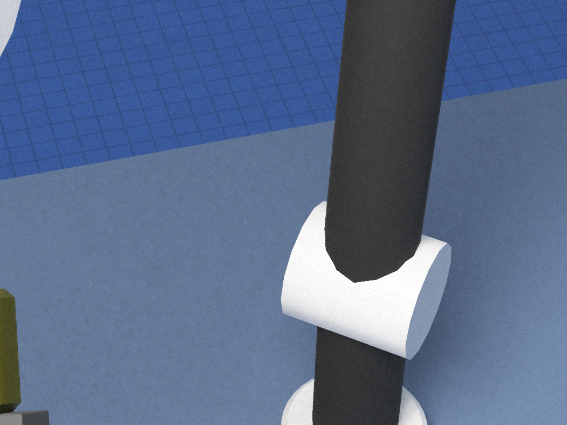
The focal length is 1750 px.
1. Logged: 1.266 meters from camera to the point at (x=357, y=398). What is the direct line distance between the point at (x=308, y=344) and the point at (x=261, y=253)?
about 0.109 meters
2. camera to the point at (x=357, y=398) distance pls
1.266 meters
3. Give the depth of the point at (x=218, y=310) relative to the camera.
about 1.469 meters
